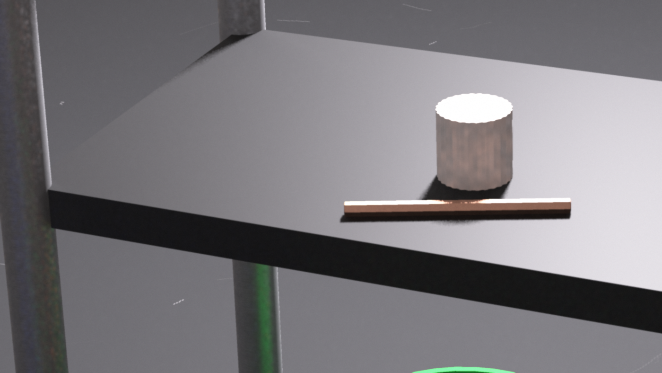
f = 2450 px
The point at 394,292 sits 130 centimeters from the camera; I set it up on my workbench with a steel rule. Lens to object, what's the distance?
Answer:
130 centimeters
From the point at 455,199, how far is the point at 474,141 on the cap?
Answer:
2.1 centimeters
